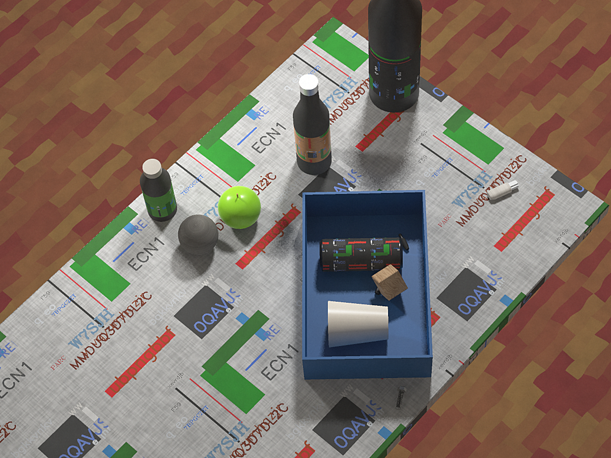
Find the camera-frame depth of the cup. 2.31 m
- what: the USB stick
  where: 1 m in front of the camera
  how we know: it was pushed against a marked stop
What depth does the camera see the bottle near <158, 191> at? 2.42 m
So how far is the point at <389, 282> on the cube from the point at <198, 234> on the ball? 0.32 m
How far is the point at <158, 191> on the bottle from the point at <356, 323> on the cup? 0.4 m
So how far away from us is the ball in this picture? 2.41 m
